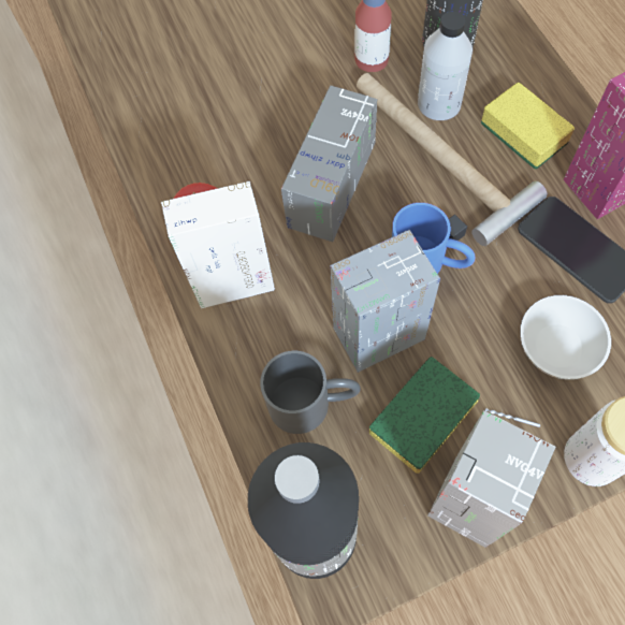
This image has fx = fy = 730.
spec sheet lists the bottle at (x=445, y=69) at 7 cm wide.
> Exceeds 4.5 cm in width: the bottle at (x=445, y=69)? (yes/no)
Yes
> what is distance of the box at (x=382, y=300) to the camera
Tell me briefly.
The box at (x=382, y=300) has a depth from the camera of 85.2 cm.
